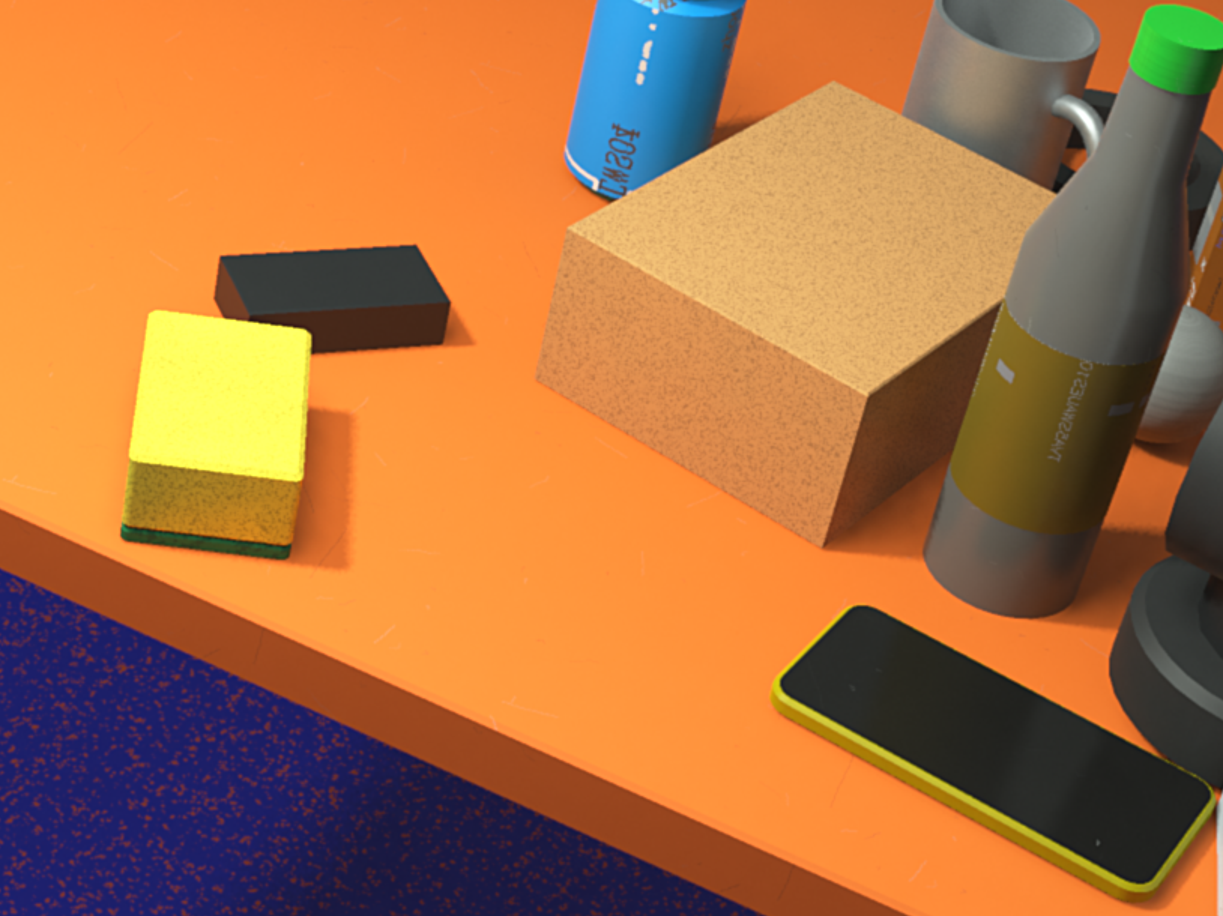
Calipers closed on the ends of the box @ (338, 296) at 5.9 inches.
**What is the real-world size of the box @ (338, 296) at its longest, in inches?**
5.9

